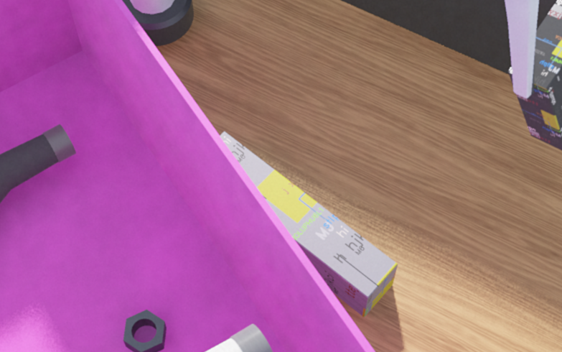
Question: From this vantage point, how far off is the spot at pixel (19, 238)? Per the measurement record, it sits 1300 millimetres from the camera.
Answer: The spot at pixel (19, 238) is at a depth of 1300 millimetres.

